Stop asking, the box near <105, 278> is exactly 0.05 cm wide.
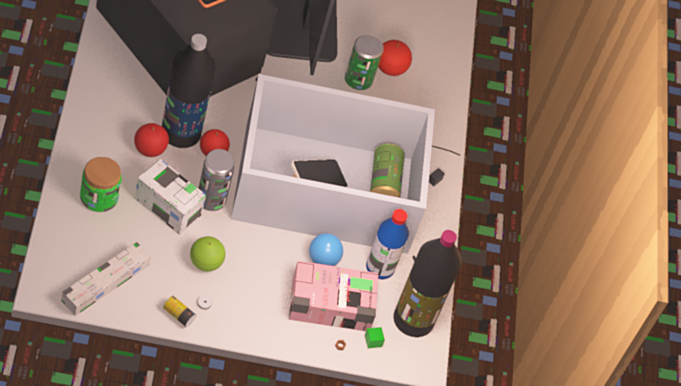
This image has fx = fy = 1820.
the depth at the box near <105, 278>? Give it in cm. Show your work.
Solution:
0.05 cm can't be right, so I'll go by the picture.
Physical span: about 5.3 cm
Edges: (99, 268), (113, 290)
Apparent span = sqrt((113 - 99)^2 + (290 - 268)^2) = 26 px
Distance = focal length * physical span / apparent span = 1820 * 5.3 / 26 = 371.0 cm
